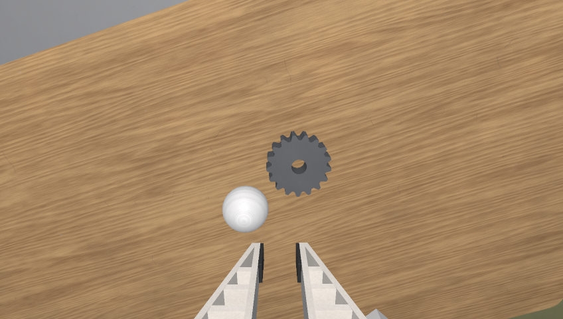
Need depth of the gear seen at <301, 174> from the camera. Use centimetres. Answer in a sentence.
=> The gear seen at <301, 174> sits about 24.9 centimetres away.
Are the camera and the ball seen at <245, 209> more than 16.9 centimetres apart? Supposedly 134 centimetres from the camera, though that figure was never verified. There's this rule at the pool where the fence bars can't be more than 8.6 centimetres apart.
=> yes
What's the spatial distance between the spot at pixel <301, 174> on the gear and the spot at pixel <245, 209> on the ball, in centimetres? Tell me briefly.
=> Around 5.7 centimetres, point to point.
